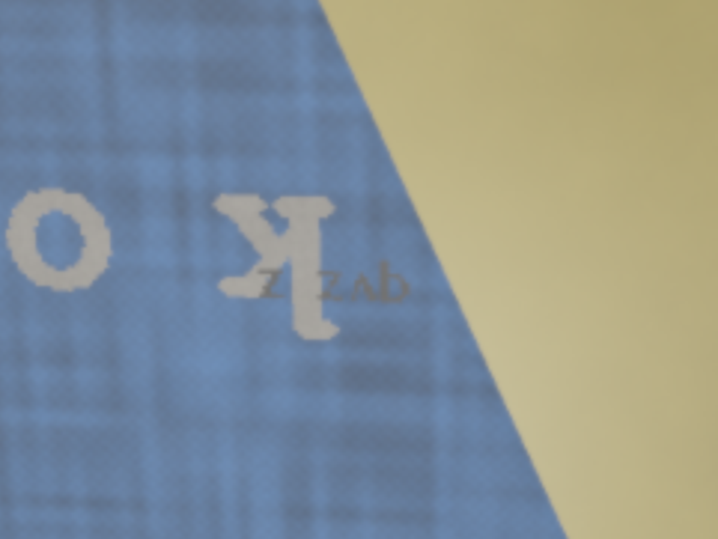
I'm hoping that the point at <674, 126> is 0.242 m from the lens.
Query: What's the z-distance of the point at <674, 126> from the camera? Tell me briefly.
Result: 0.191 m from the camera.
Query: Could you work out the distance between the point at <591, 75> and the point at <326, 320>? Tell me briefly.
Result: It's about 0.047 m.
